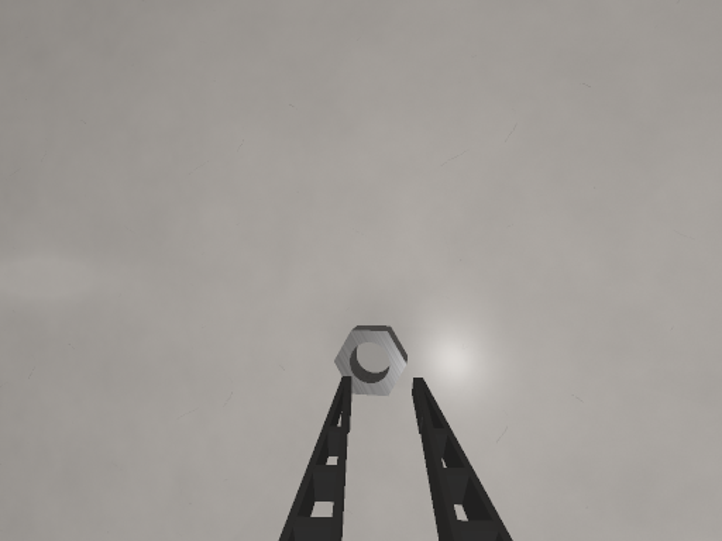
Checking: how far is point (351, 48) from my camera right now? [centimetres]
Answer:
Point (351, 48) sits about 21 cm away.
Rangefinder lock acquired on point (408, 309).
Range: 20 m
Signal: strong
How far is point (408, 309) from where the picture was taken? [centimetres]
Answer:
Roughly 20 cm. The 20 m figure must have the wrong number or unit.
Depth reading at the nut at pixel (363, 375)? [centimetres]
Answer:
Estimated at 19 cm.
